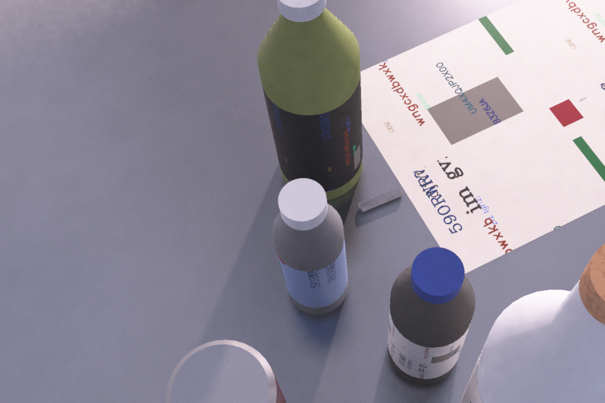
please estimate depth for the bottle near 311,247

Around 0.5 m.

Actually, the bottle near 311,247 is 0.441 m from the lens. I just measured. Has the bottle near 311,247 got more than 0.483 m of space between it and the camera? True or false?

False.

